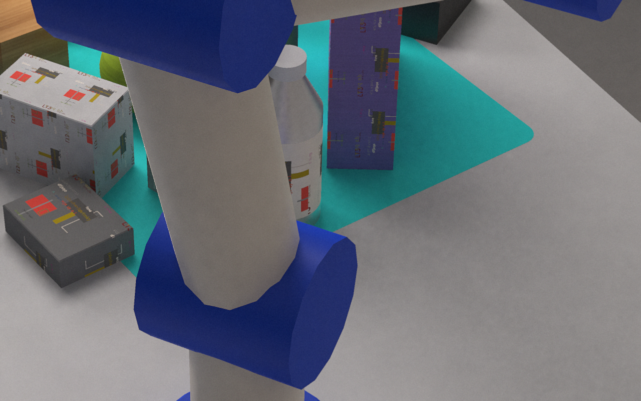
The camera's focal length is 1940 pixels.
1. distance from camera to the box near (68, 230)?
Maybe 1.48 metres.
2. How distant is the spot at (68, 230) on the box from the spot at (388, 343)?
Estimated: 0.26 metres.
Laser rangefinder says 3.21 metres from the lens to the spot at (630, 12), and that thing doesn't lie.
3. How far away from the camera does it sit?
Depth: 3.21 metres.
